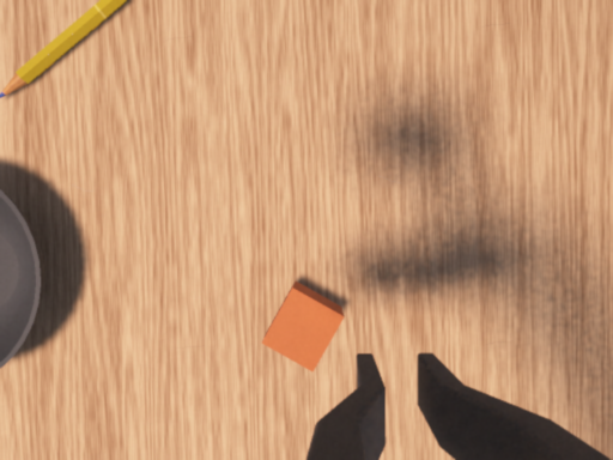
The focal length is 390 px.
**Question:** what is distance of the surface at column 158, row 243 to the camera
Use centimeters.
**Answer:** 27.9 centimetres.

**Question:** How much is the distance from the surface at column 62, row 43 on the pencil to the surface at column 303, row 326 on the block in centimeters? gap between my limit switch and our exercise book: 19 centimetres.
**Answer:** 25.3 centimetres.

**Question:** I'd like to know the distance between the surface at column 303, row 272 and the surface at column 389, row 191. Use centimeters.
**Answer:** 8.4 centimetres.

